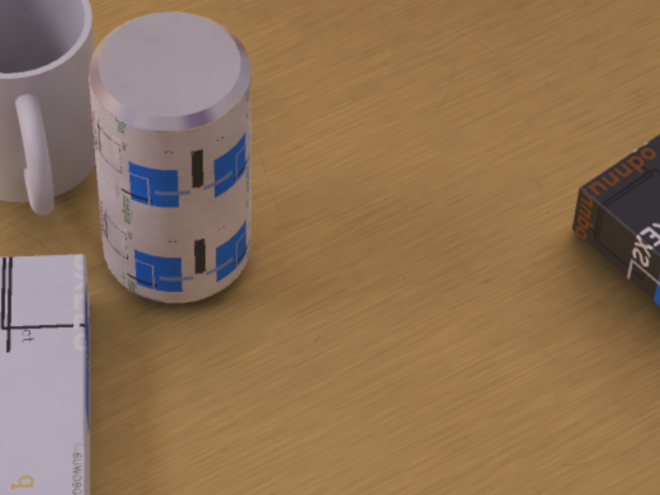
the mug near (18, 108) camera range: 0.98 meters.
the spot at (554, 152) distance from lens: 1.06 meters.
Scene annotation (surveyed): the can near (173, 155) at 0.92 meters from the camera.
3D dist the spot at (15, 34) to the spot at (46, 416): 0.21 meters.
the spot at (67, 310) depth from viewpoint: 0.96 meters.
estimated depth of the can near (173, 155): 0.92 meters.
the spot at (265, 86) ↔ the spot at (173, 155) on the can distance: 0.17 meters.
